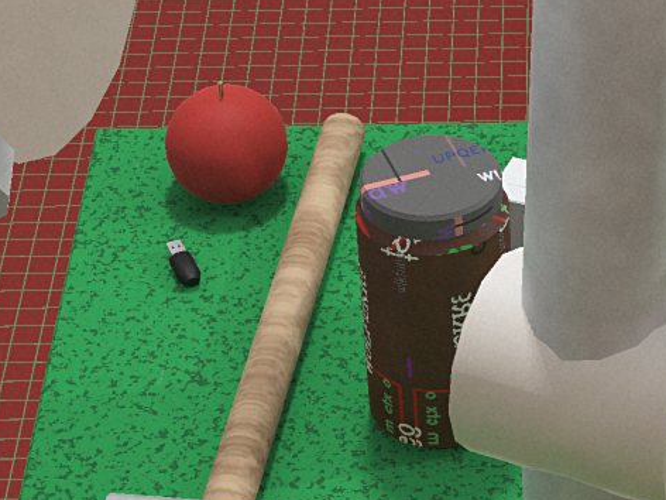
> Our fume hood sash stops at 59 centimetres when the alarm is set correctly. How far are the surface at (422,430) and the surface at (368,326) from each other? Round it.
6 centimetres
